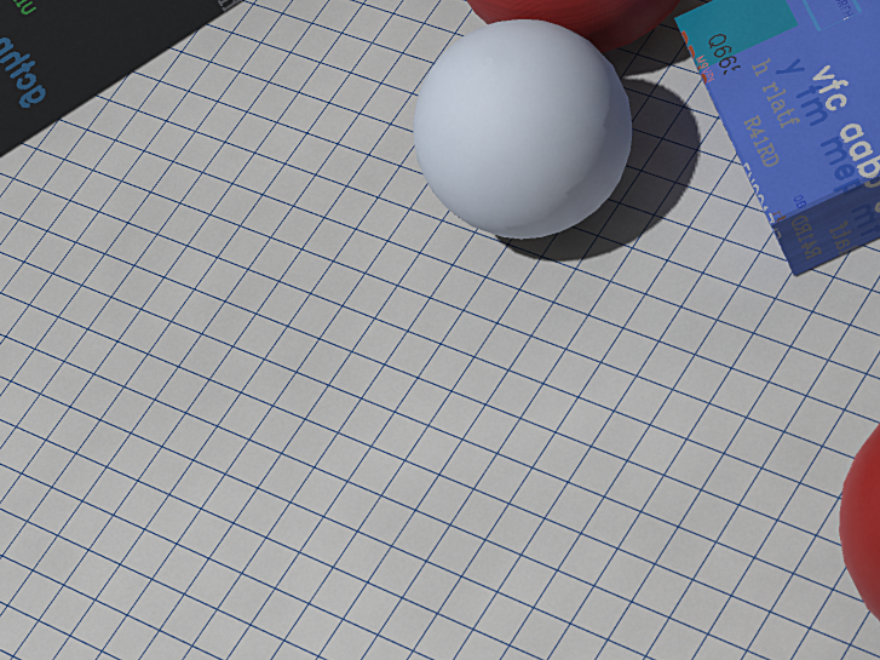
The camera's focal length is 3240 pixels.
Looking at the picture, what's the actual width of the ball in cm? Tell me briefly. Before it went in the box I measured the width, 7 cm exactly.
From what you told me, 7 cm.
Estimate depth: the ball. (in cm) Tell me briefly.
Depth: 101 cm.
